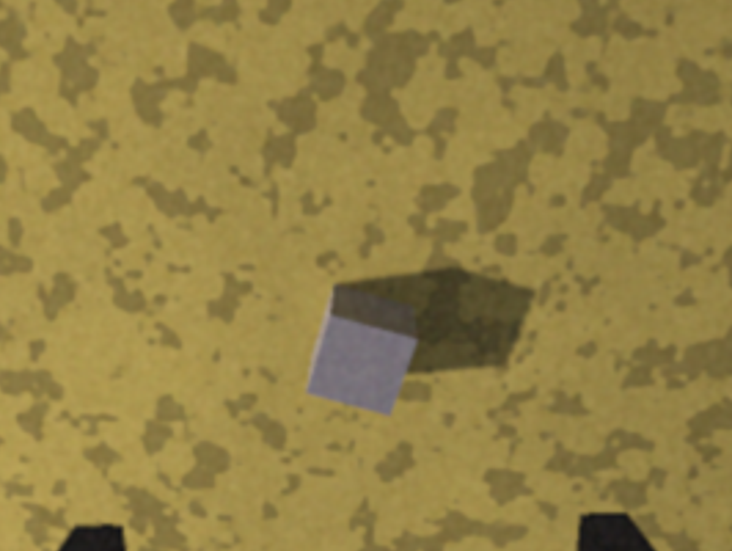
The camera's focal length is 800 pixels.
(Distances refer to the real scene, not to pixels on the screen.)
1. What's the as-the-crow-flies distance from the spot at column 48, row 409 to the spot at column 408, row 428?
Roughly 4.4 in.
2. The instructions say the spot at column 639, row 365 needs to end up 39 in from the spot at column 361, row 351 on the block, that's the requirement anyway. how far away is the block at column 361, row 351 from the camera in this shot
That's 8.3 in.
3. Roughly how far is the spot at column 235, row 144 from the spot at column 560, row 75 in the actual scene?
I'd say 3.4 in.
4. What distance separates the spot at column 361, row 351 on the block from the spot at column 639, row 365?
3.4 in or so.
